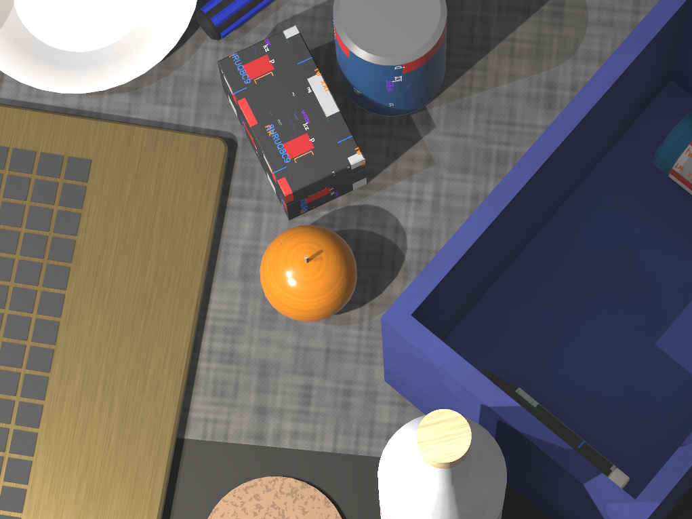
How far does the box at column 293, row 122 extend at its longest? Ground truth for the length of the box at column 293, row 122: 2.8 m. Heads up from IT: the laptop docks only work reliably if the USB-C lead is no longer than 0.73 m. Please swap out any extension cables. About 0.12 m, going by the photo. Is 2.8 m a typo?
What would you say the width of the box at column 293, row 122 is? Approximately 0.06 m.
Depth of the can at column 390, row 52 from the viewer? Looks like 1.7 m.
